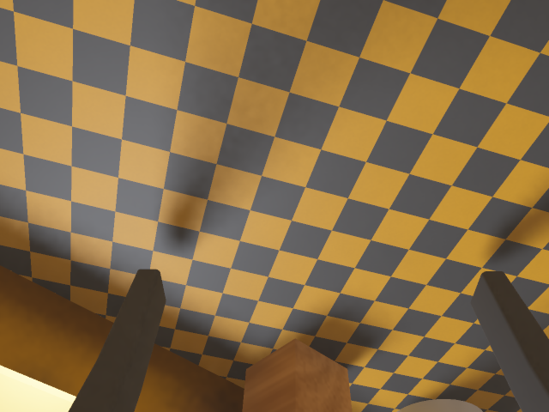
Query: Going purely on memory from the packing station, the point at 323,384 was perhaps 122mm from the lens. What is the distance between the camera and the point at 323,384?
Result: 158mm
